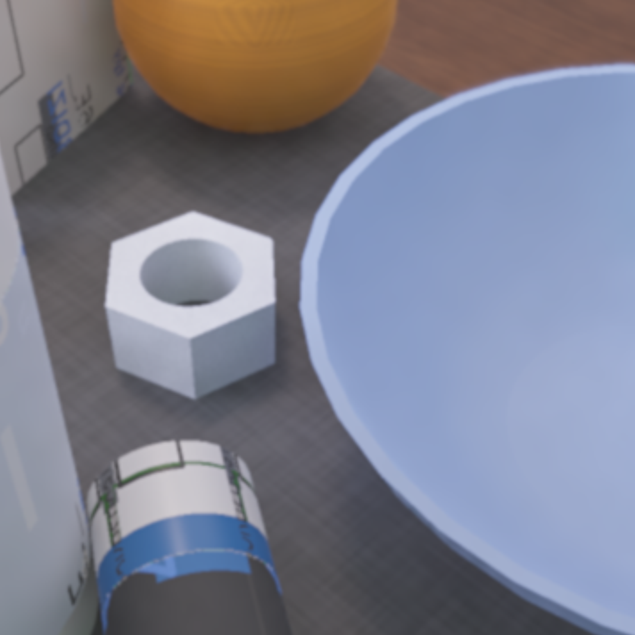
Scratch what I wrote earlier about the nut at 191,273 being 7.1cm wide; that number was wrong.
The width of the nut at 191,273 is 3.8cm.
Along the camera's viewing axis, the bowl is 25.9cm out.
